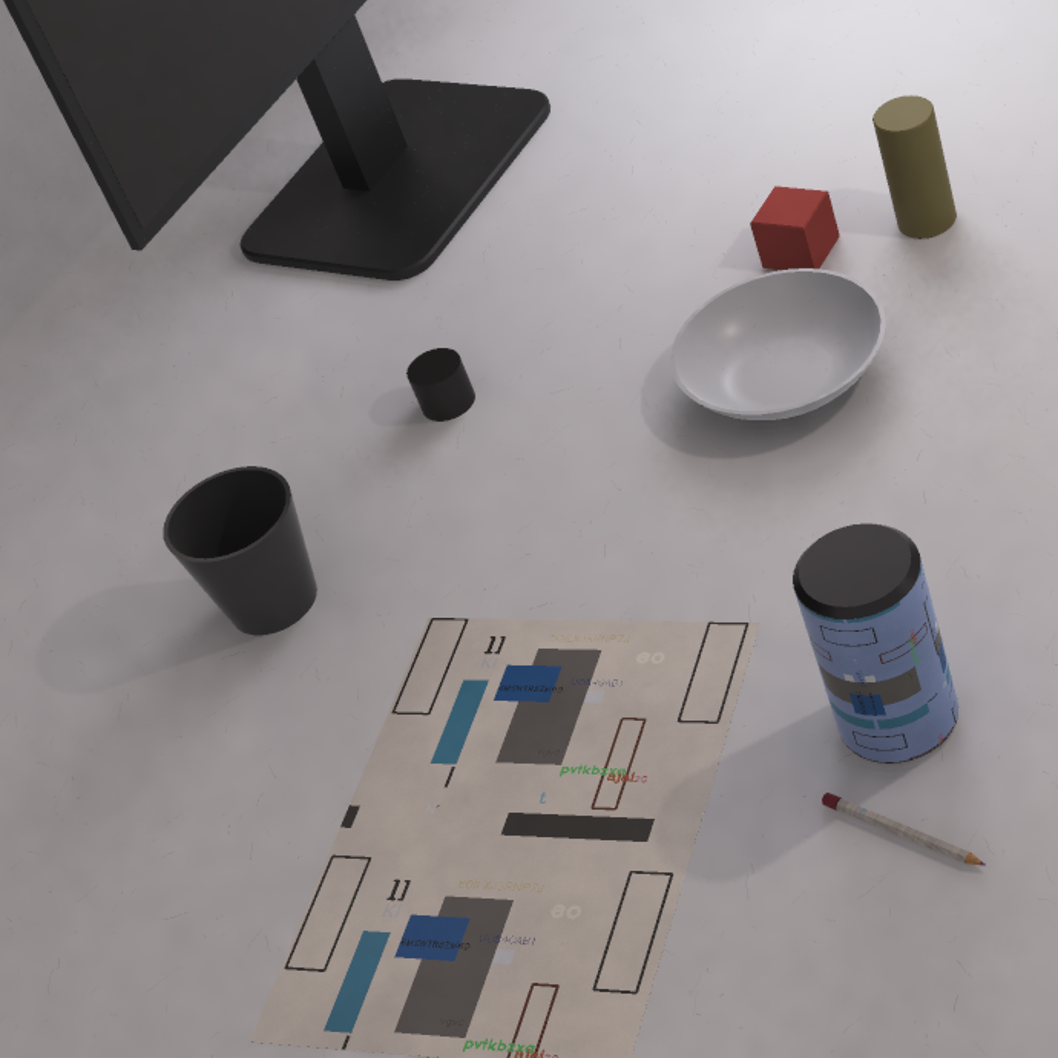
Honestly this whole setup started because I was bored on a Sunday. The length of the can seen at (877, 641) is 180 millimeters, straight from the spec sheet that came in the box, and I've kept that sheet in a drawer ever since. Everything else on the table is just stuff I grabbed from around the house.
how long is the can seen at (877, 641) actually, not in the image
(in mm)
180 millimeters
